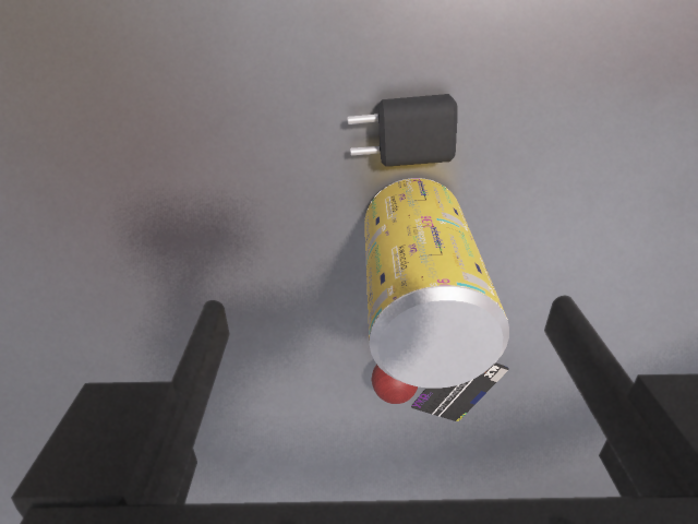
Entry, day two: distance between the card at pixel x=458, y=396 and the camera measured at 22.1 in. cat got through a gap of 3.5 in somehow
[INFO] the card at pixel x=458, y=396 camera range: 22.1 in
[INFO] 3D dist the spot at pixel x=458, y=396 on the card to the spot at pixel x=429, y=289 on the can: 13.9 in
